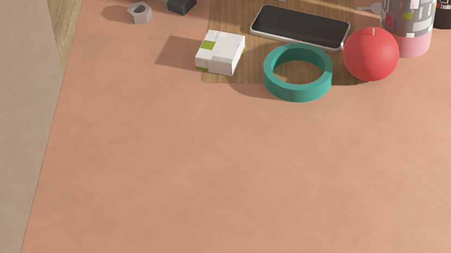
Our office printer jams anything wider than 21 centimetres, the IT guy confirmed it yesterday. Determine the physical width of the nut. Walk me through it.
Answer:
Depth: about 134.9 cm
Opposite edges: (127, 14), (151, 11)
Span in pixels = sqrt((151 - 127)^2 + (14 - 11)^2) = 24 px
Focal length: about 890 px
Real span = depth * span in pixels / focal length = 134.9 * 24 / 890 = 3.6 cm
